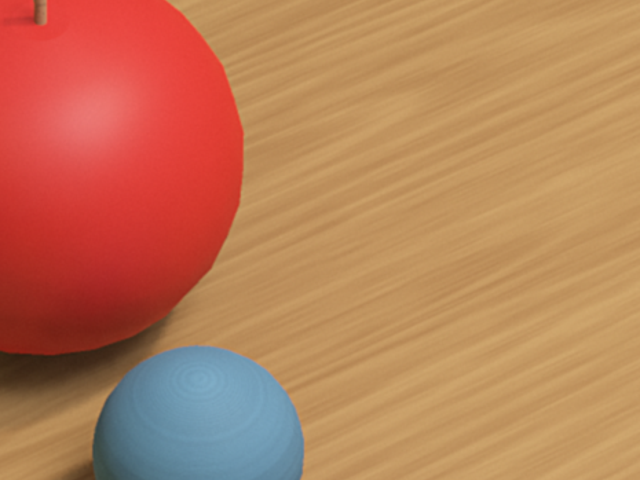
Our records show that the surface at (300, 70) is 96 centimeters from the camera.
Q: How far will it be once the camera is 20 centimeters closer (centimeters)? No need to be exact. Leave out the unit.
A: 76
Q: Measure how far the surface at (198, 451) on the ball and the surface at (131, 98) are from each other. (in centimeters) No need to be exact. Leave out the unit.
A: 6
